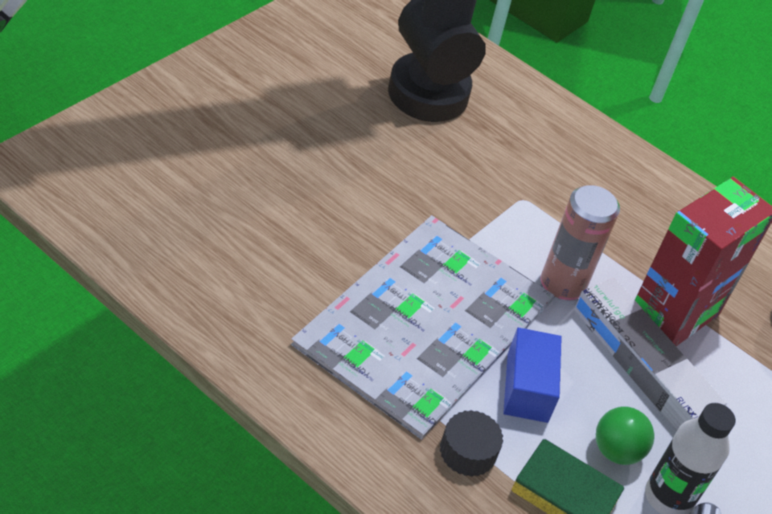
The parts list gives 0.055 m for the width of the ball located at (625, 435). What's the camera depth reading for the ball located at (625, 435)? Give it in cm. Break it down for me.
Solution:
True span = 5.5 cm (as stated)
Edge pixels: (604, 415), (645, 456)
Span in the image = sqrt((645 - 604)^2 + (456 - 415)^2) = 58 px
Focal length ≈ 1200 px
Distance from the camera = focal length * true span / span in the image = 1200 * 5.5 / 58 = 113.8 cm
